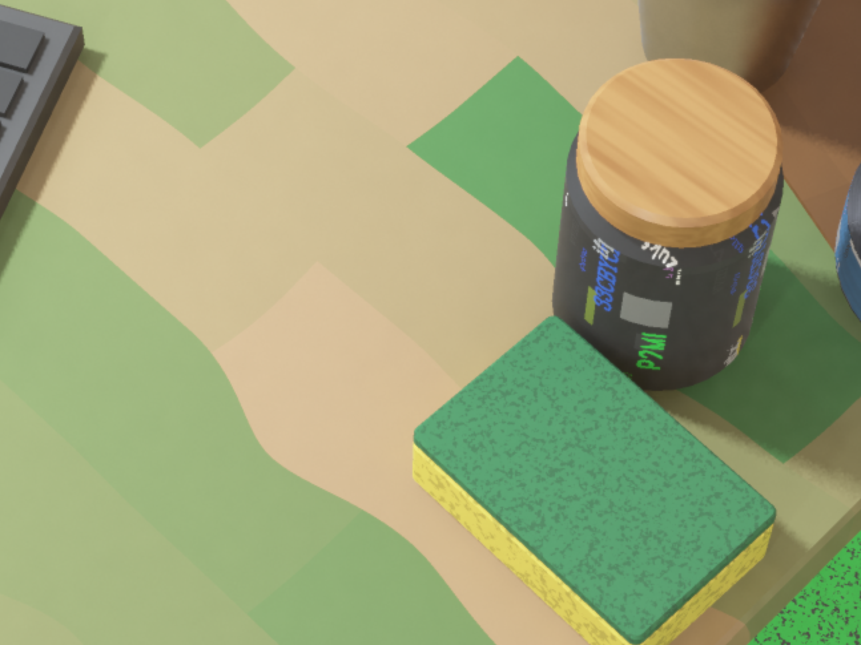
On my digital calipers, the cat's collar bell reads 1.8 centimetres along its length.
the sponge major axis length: 9.9 centimetres
